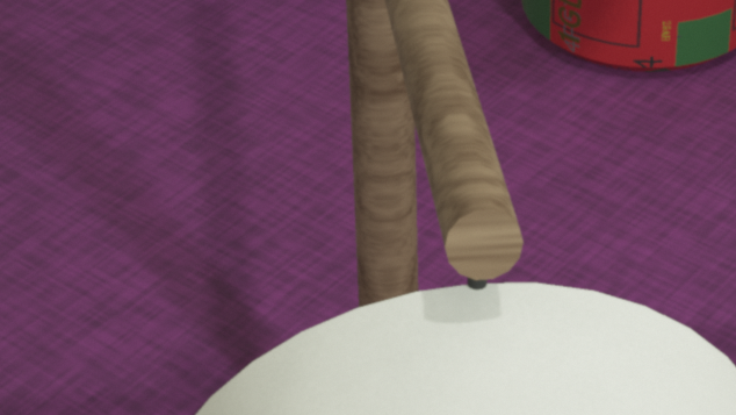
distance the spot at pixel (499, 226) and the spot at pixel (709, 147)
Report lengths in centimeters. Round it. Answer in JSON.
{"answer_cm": 44}

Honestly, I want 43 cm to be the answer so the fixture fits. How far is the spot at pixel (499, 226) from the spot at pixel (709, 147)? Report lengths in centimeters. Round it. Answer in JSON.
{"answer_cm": 44}

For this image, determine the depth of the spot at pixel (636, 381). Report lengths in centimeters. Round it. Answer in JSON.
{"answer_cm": 33}

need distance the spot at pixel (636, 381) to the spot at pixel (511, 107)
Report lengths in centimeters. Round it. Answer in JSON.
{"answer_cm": 45}

